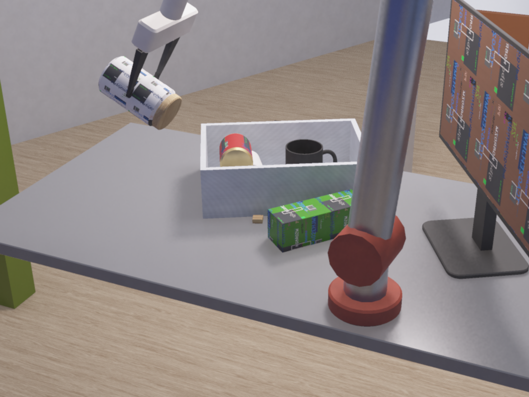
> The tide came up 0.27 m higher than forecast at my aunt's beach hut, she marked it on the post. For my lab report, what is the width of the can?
Approx. 0.07 m.
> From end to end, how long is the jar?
Approx. 0.16 m.
